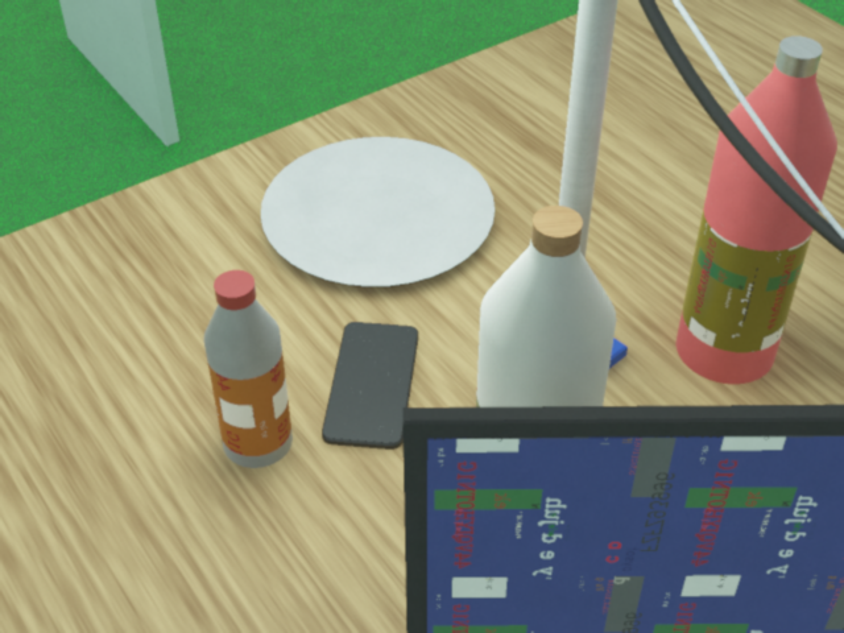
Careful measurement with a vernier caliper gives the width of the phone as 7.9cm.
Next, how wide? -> 7.9cm
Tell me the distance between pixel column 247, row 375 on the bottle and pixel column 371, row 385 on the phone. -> about 18.4cm
